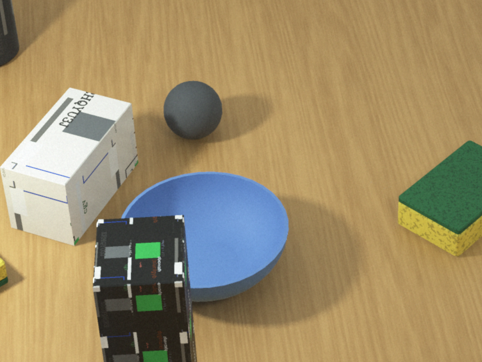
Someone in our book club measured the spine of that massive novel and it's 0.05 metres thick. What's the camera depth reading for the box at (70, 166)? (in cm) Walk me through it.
Physical size ≈ 9.7 cm
Opposite edges: (29, 133), (112, 196)
Size in pixels = sqrt((112 - 29)^2 + (196 - 133)^2) = 104 px
Focal length ≈ 1510 px
Distance from the camera = focal length * physical size / size in pixels = 1510 * 9.7 / 104 = 140.8 cm
